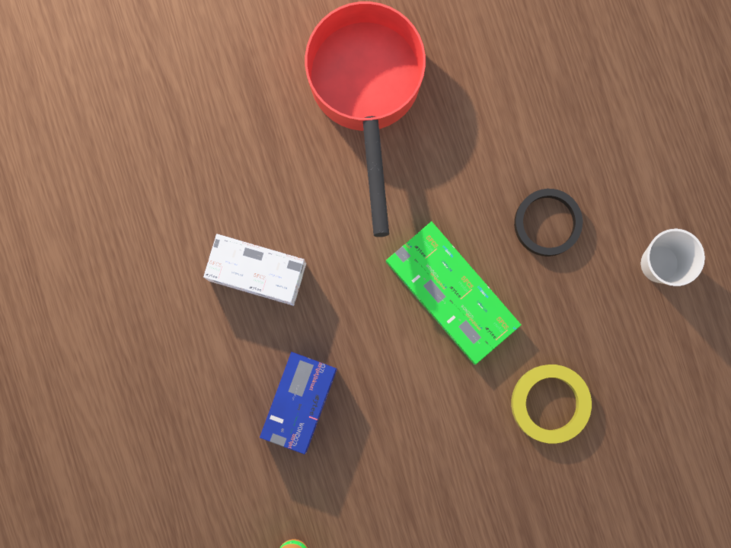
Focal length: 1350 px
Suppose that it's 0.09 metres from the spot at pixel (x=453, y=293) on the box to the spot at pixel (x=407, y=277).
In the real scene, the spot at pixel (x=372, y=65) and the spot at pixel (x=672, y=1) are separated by 0.59 metres, point to point.
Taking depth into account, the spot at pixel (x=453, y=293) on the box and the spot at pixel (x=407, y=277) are 0.09 metres apart.
